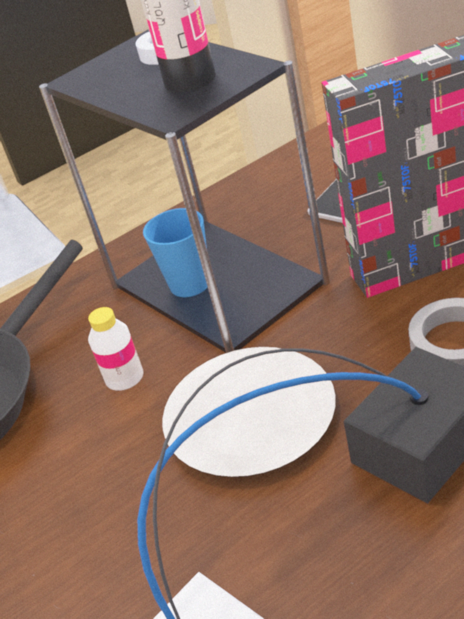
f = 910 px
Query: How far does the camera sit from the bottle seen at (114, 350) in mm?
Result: Around 1088 mm.
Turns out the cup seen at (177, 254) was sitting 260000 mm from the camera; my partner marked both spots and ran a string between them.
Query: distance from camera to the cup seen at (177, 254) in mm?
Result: Roughly 1174 mm. The 260000 mm figure must have the wrong number or unit.
